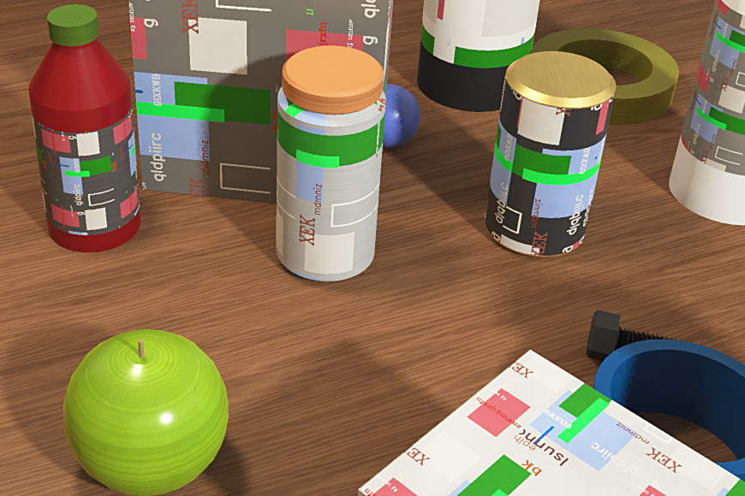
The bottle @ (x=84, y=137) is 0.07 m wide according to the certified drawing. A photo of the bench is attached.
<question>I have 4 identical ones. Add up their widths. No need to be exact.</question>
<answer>0.28 m.</answer>
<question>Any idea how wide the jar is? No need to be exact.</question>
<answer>0.07 m.</answer>
